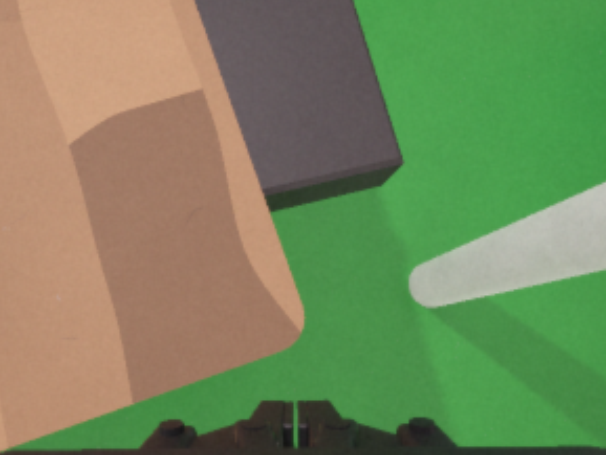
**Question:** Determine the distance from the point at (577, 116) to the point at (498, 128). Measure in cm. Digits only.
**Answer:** 18.7

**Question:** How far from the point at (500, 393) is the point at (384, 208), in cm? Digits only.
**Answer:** 42.5

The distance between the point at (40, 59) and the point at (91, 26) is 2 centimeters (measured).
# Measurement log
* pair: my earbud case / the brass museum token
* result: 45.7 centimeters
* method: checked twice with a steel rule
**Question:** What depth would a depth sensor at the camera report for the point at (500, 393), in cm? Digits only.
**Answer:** 104.3

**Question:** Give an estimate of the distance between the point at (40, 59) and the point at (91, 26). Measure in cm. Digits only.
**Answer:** 2

